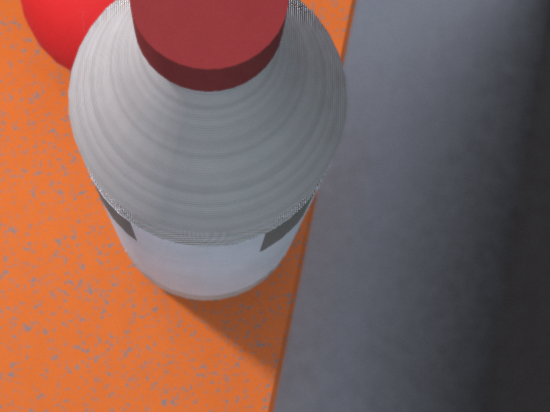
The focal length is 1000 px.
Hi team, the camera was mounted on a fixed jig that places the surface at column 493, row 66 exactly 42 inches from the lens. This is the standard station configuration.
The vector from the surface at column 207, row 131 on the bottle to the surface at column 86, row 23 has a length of 4 inches.
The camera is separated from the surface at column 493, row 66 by 42 inches.
